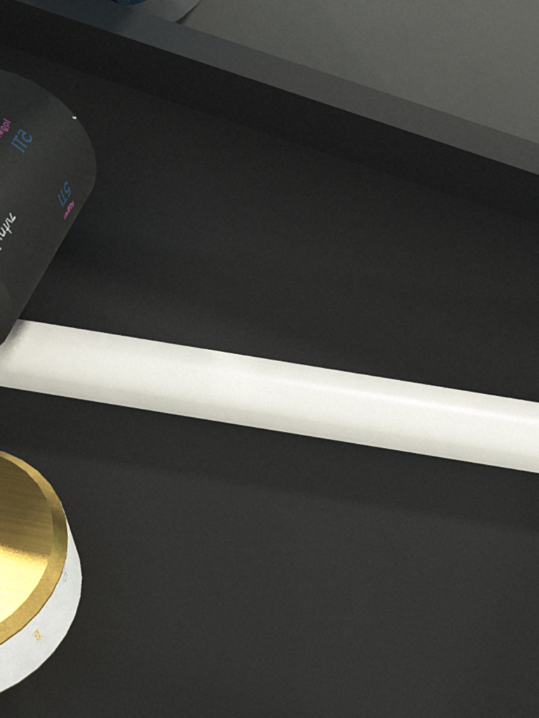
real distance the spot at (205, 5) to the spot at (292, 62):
3.6 inches
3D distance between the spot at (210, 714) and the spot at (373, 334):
5.9 inches
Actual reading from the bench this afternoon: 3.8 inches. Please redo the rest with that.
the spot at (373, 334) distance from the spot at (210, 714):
3.8 inches
